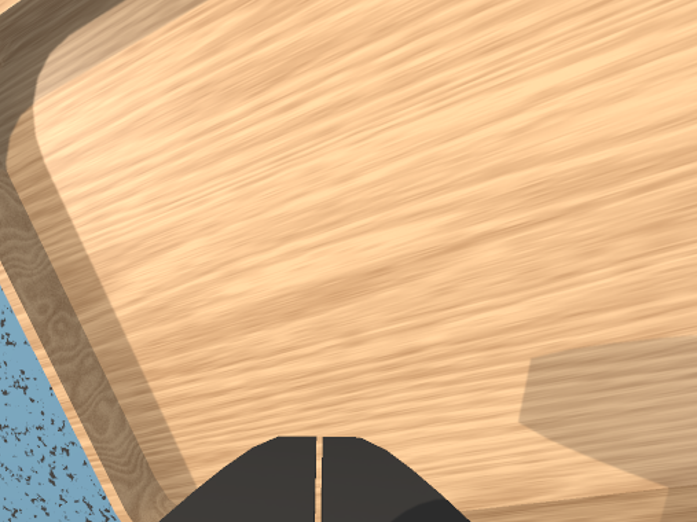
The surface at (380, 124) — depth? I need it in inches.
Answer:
The surface at (380, 124) is at a depth of 4.3 inches.
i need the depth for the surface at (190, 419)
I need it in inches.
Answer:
The scene depth at the surface at (190, 419) is 5.7 inches.
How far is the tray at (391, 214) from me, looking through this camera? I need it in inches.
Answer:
Along the camera's viewing axis, the tray at (391, 214) is 4.5 inches out.
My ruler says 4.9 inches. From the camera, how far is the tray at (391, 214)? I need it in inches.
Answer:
The tray at (391, 214) is at a depth of 4.9 inches.
